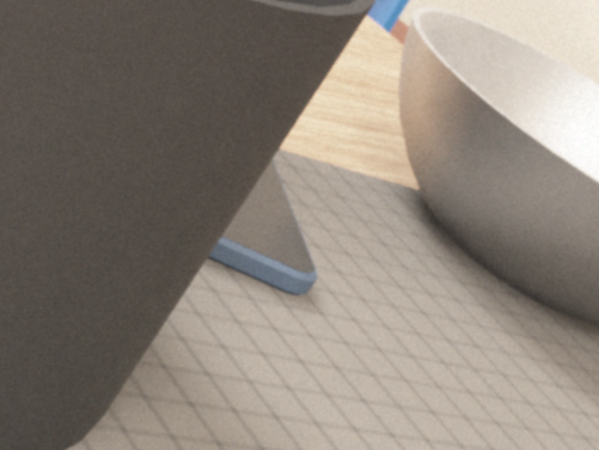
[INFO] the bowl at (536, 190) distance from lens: 60.9 centimeters
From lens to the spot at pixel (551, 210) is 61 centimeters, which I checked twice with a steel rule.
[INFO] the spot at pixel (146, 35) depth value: 30.5 centimeters
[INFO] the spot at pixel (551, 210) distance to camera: 61 centimeters
